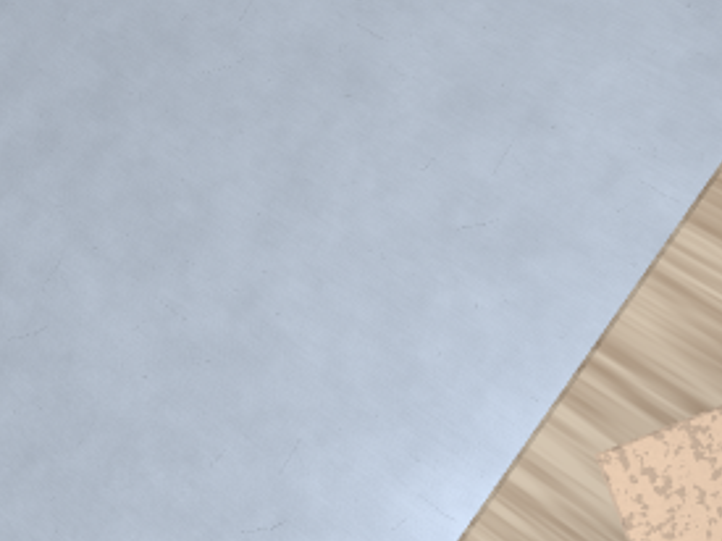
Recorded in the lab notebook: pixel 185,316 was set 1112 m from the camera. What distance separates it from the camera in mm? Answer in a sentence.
About 1112 mm, going by the photo. Is 1112 m a typo?
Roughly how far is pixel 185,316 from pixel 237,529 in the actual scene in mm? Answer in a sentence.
That's roughly 198 mm.
